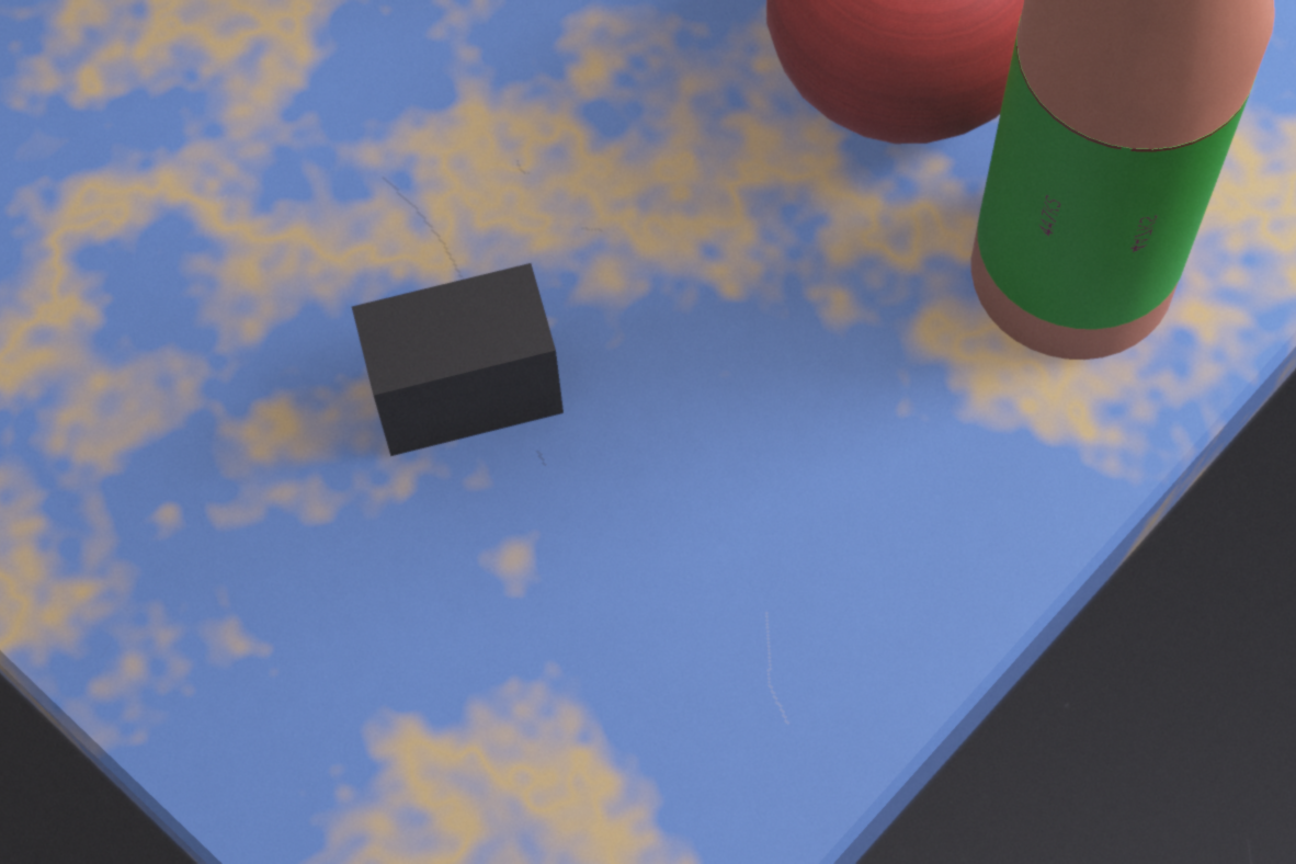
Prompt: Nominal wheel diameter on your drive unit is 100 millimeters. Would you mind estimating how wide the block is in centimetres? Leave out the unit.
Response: 3.9

